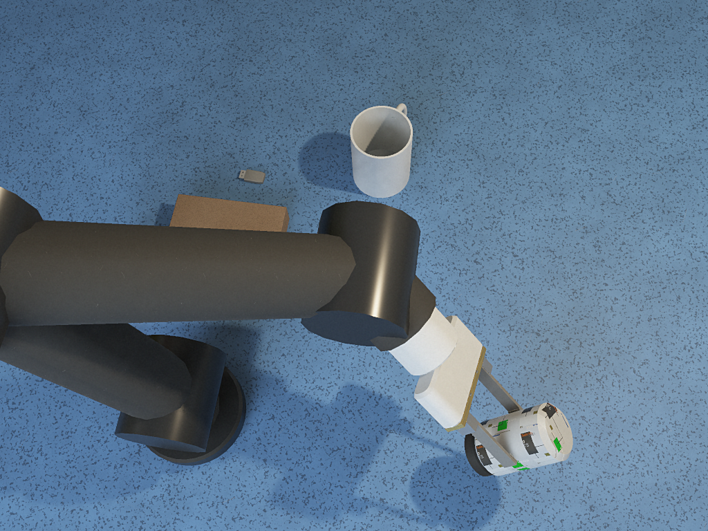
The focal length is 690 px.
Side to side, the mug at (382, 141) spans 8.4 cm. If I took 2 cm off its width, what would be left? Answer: 6.4 cm
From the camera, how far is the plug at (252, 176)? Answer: 107.1 cm
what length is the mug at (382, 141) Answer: 13.6 cm
